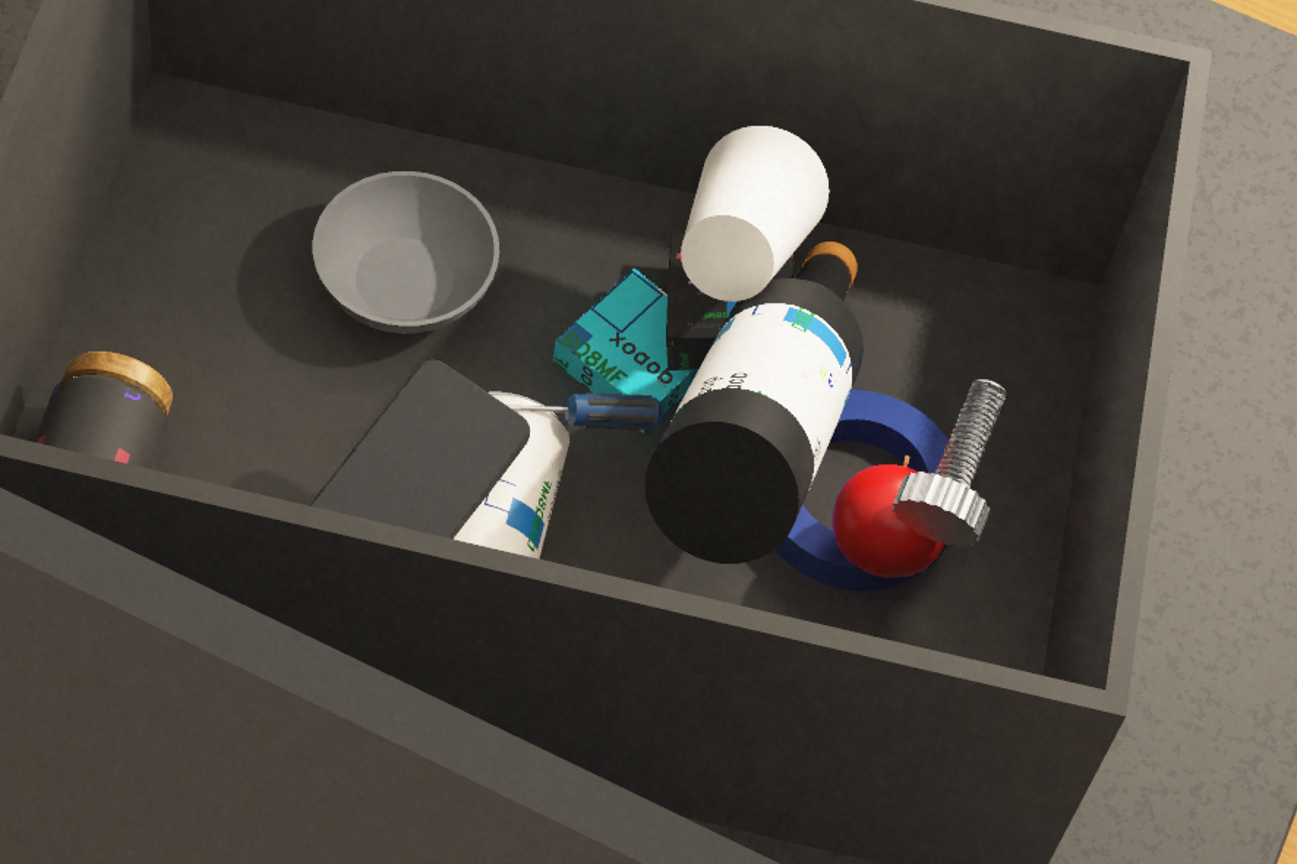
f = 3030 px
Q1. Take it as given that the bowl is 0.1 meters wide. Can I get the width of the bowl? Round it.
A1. I'll go with the given 0.1 meters.

